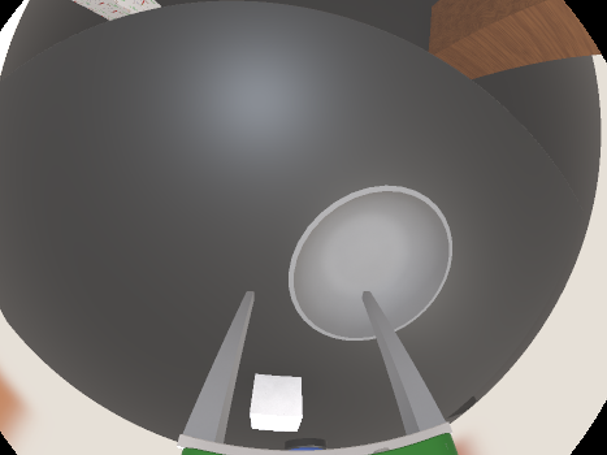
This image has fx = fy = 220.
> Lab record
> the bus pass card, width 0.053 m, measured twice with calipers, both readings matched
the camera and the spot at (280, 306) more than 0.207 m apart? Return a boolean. false
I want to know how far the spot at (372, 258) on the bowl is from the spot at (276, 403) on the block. Roughly 0.171 m.
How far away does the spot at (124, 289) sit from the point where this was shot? Somewhere near 0.163 m.
